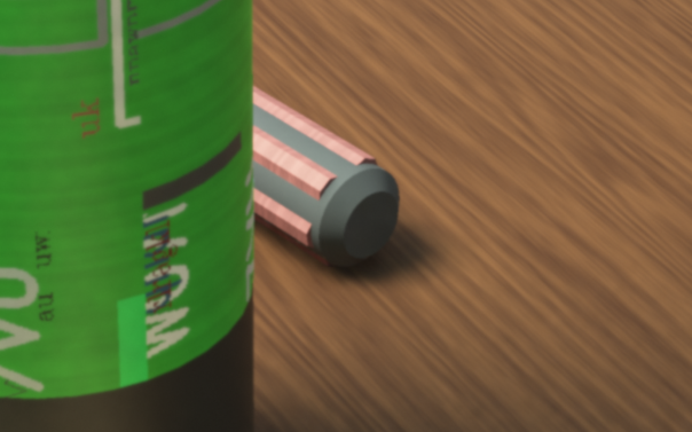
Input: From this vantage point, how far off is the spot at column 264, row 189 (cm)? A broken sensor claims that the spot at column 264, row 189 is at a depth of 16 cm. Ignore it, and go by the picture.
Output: 49.5
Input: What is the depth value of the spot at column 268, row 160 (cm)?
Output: 49.3
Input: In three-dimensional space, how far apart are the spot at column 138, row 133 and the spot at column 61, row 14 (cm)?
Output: 2.2
